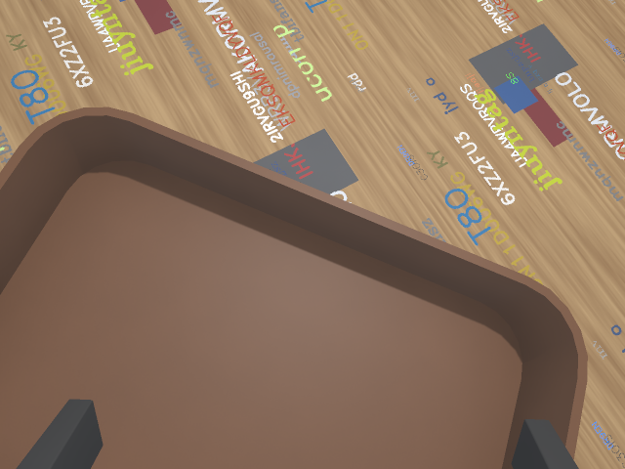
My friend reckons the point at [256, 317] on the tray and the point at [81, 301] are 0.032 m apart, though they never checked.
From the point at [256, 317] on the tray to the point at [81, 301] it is 0.087 m.
